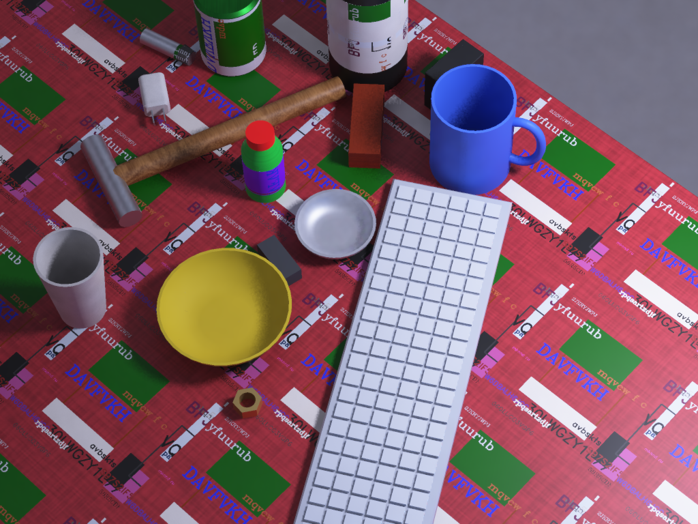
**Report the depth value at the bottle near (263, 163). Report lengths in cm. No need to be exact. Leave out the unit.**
193

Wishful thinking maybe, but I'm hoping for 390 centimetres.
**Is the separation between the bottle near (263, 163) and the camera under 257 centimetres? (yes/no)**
yes

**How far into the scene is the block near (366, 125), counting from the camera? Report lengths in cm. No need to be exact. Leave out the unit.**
200

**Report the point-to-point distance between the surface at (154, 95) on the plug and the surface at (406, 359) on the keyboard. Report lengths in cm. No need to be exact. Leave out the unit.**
43

